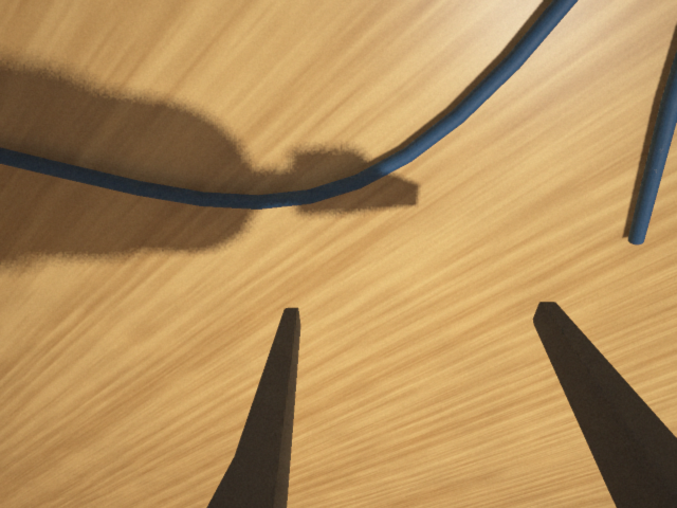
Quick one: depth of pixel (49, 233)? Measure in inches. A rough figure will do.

approx. 7 inches

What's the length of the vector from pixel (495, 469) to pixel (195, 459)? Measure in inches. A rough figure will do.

approx. 10 inches

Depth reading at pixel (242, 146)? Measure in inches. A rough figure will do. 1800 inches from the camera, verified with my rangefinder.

That 1800 inches doesn't fit this picture. I'd estimate 6 inches.

